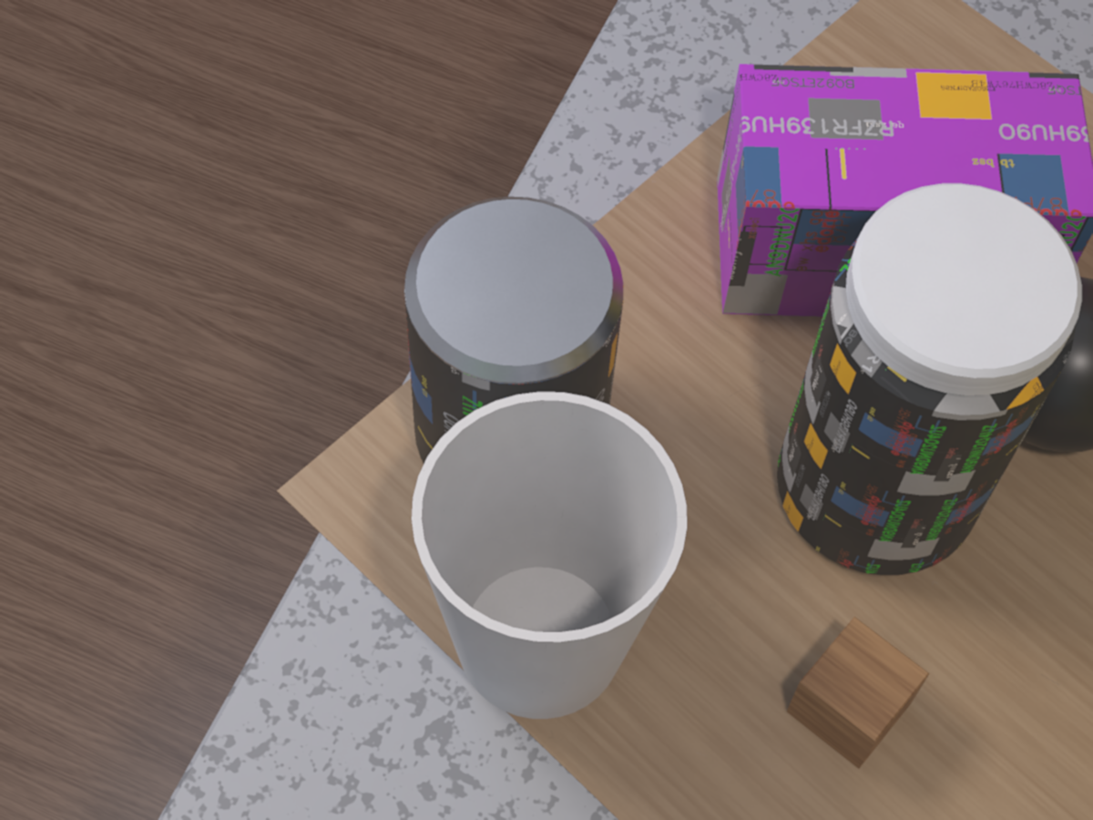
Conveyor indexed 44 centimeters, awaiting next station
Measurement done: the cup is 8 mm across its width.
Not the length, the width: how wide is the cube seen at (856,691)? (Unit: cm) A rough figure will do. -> 3 centimeters
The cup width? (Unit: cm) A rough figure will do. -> About 8 centimeters, going by the photo. Is 8 mm a typo?
